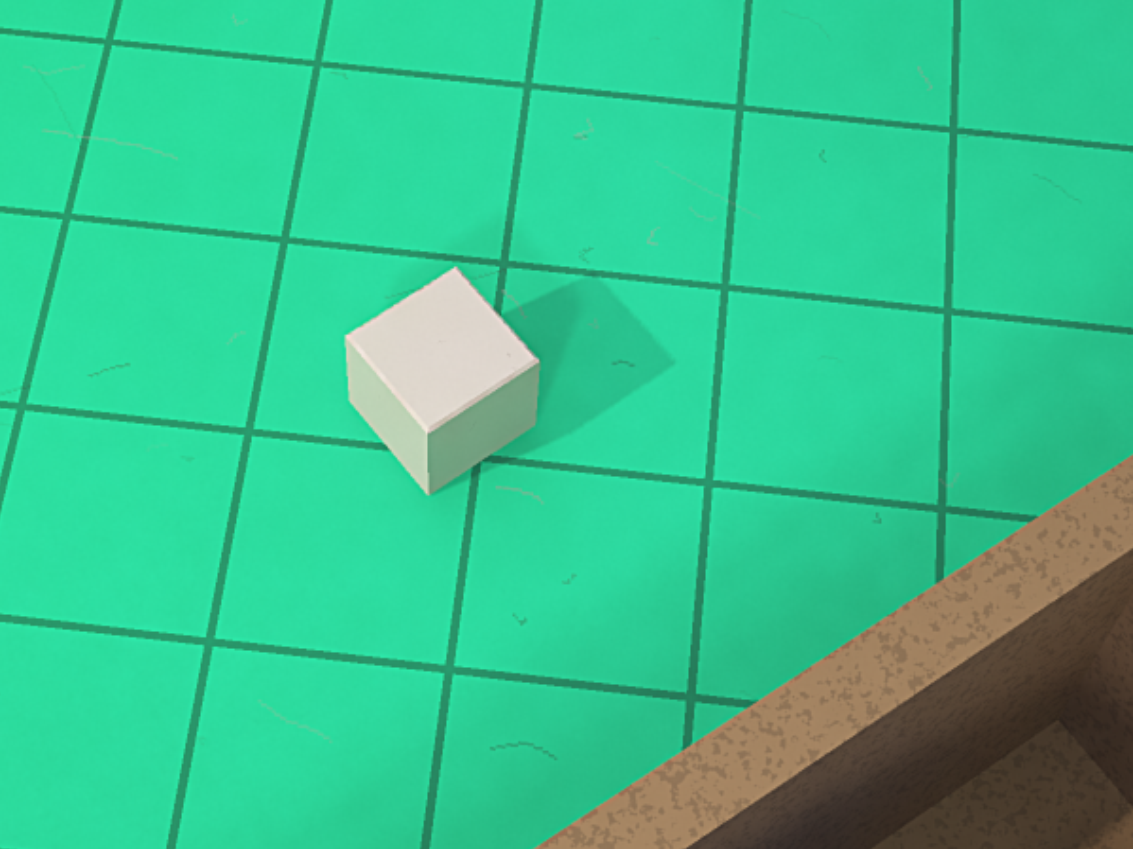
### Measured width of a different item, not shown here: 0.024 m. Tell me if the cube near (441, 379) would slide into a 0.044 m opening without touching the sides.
Yes

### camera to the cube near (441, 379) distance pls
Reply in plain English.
Depth: 0.394 m.

